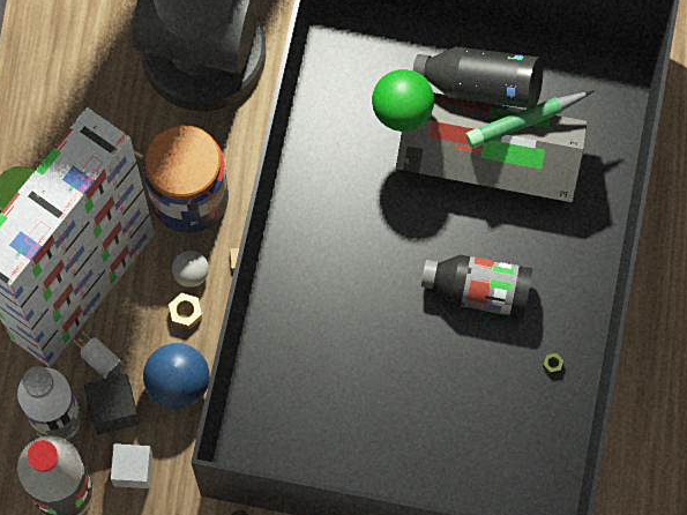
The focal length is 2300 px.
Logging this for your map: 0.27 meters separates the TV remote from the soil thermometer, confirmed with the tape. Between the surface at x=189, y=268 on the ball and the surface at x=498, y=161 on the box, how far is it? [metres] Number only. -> 0.35
